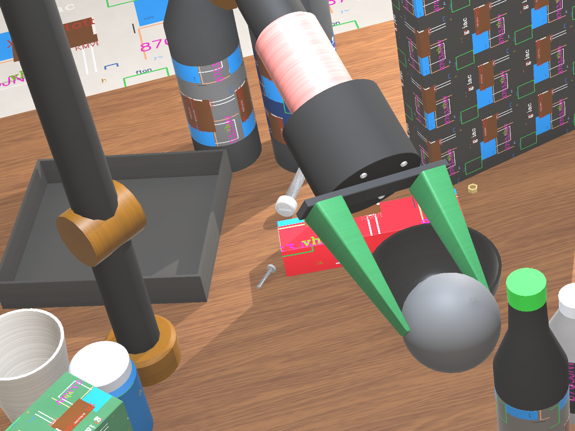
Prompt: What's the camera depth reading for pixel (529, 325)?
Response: Approximately 106.7 centimetres

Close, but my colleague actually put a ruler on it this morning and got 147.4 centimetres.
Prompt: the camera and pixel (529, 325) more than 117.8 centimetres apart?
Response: Yes

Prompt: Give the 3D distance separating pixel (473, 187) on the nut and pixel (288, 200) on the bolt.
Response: Approximately 27.5 centimetres

